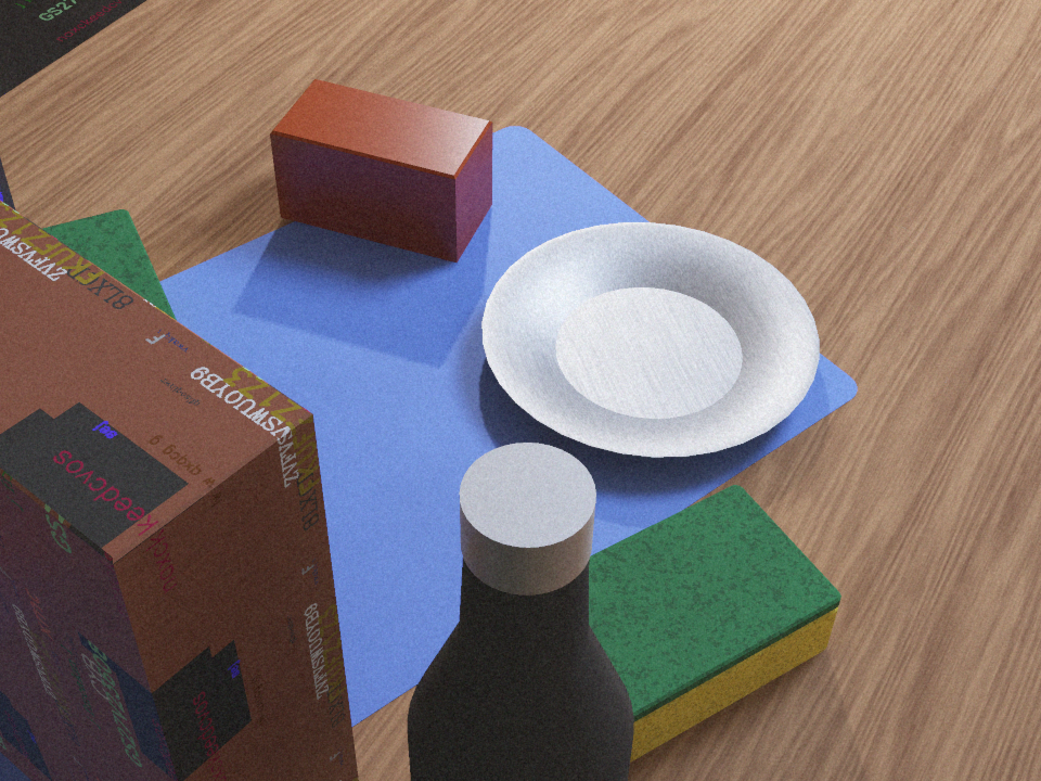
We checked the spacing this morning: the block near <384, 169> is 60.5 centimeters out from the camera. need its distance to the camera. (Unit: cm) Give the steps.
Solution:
Distance: about 60.5 cm (your figure)
Answer: 60.5 cm
